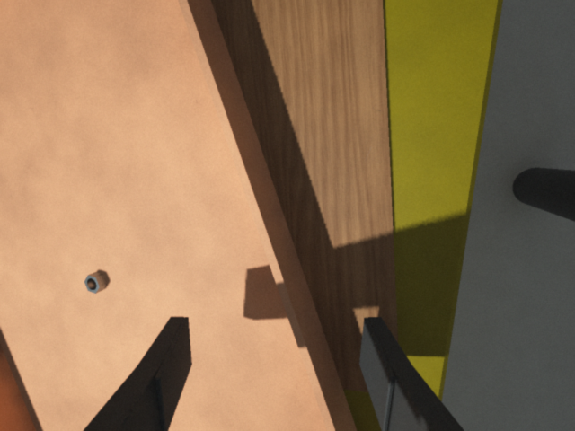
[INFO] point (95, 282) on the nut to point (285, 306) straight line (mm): 115
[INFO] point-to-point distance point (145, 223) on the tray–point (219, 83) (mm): 83
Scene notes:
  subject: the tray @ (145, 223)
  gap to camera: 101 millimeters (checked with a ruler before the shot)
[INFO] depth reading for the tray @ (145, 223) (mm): 101
